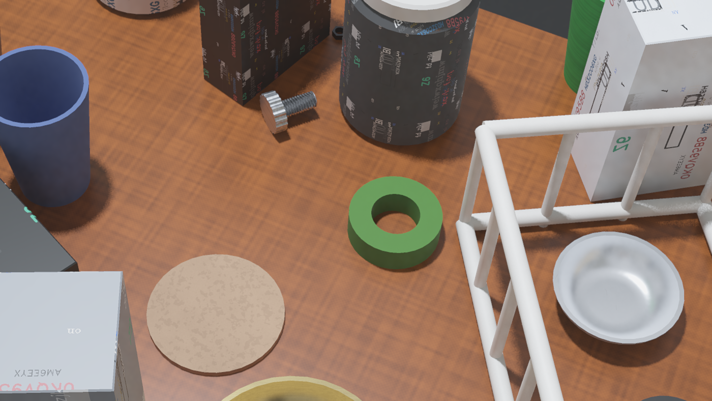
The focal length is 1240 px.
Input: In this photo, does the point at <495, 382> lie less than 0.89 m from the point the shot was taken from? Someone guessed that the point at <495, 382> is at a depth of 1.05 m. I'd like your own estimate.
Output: yes
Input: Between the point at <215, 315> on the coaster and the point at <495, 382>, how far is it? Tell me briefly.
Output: 0.18 m or so.
